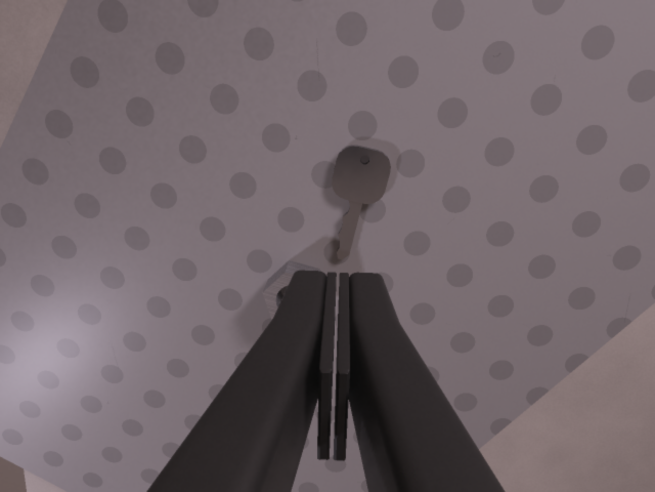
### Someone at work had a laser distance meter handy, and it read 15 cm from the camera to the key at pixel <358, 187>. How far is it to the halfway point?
7.5 cm

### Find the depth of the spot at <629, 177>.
About 14.7 cm

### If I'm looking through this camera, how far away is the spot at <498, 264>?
About 16 cm

